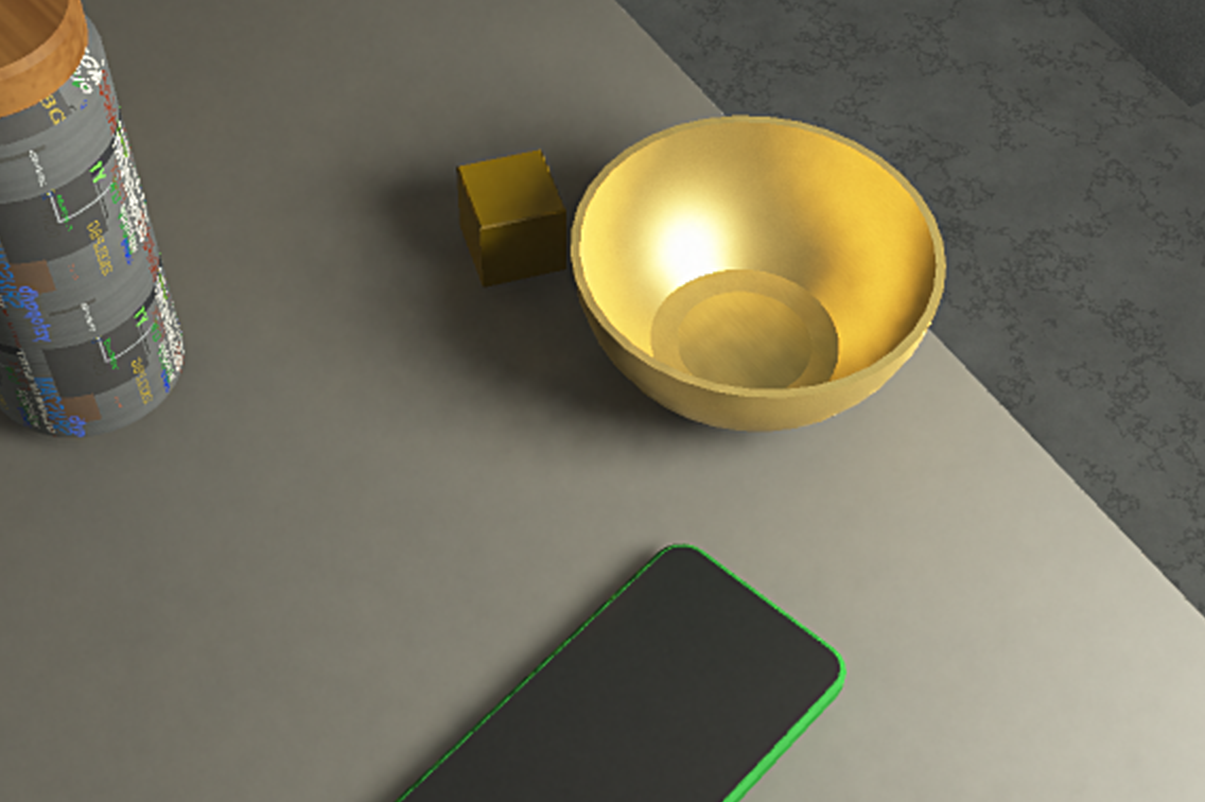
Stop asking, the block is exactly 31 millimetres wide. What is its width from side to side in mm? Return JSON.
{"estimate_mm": 31}

